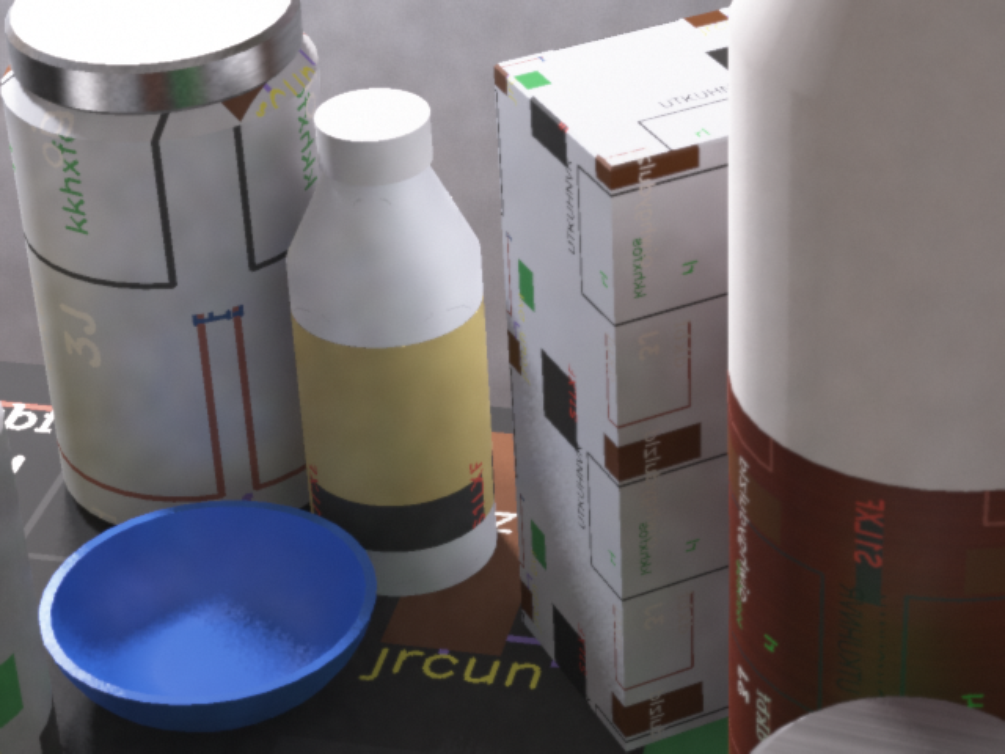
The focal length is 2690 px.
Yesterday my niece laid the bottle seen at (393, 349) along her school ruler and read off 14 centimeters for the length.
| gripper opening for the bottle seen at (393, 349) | 5 centimeters |
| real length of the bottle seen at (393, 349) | 14 centimeters |
